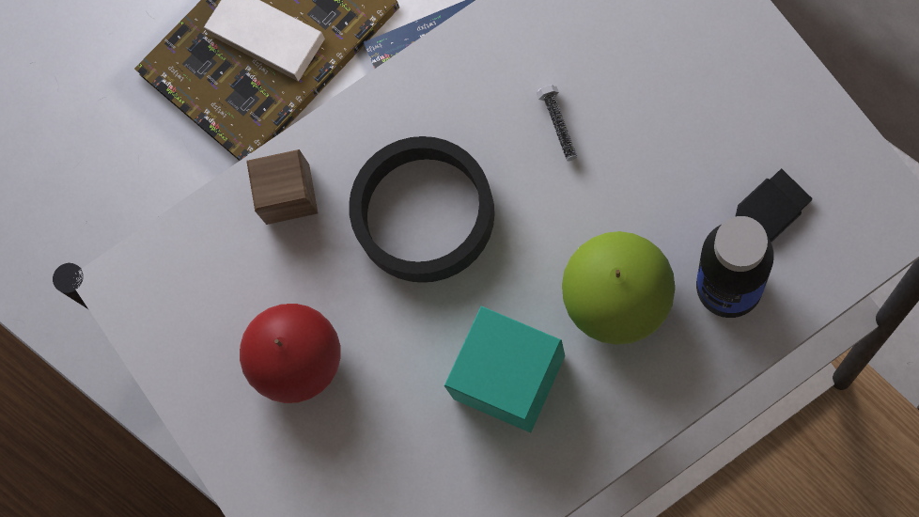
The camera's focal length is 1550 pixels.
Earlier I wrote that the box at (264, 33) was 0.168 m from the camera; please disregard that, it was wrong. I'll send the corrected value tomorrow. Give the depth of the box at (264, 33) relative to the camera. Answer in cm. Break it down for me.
True size: about 11.9 cm
Opposite edges: (216, 7), (312, 57)
Apparent size = sqrt((312 - 216)^2 + (57 - 7)^2) = 108 px
Depth = focal length * true size / apparent size = 1550 * 11.9 / 108 = 170.8 cm
